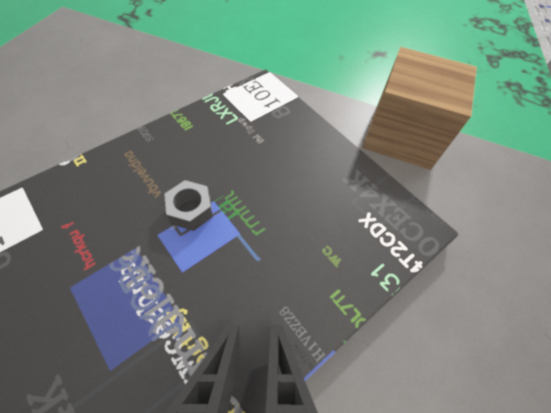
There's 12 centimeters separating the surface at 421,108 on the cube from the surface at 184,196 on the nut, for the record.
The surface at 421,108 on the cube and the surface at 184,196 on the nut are 12 centimeters apart.
